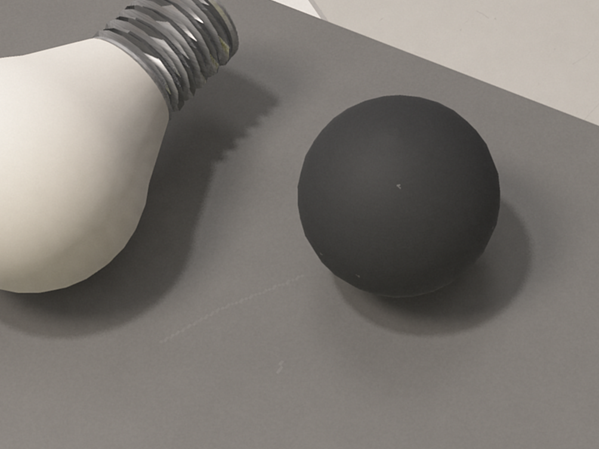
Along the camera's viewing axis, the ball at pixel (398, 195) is 28.8 cm out.
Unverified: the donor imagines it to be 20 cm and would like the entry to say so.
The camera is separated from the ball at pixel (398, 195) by 28.8 cm.
